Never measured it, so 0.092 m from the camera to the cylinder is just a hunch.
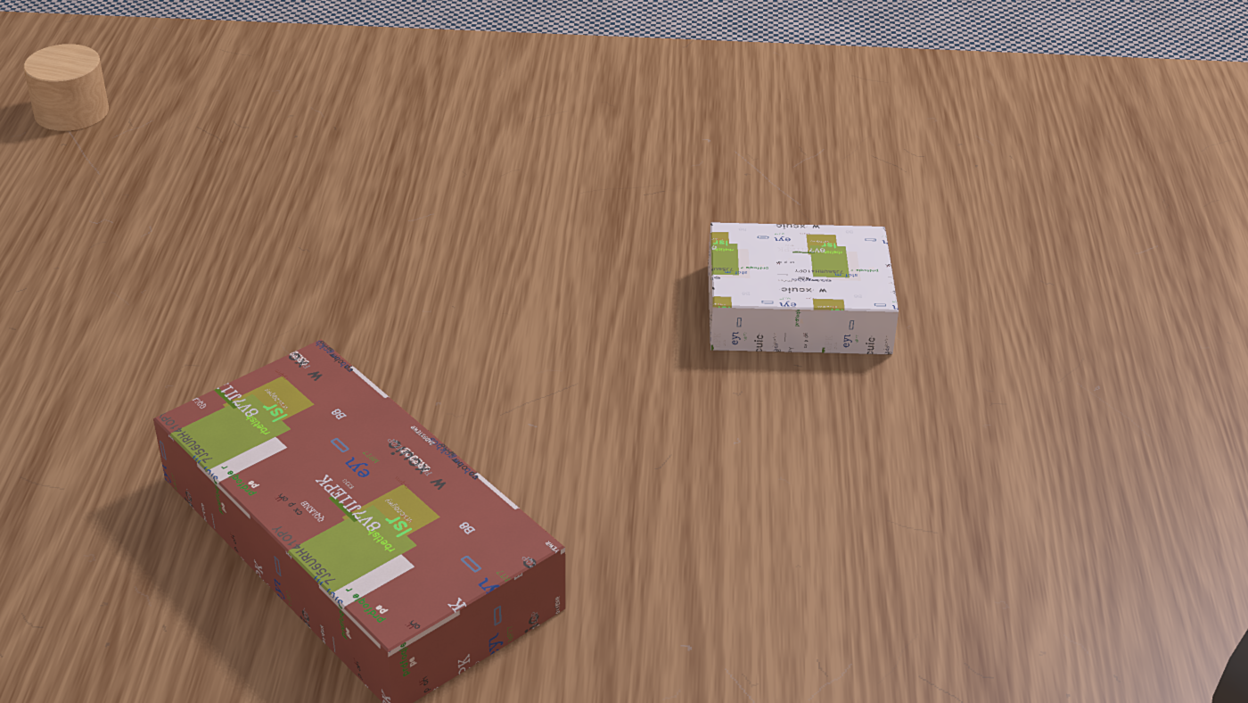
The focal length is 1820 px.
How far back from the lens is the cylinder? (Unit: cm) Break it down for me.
Physical size ≈ 4.1 cm
Edges: (30, 94), (102, 80)
Size in the image = √((102 − 30)² + (94 − 80)²) = 73 px
Distance from the camera = focal length × physical size / size in the image = 1820 × 4.1 / 73 = 102.2 cm
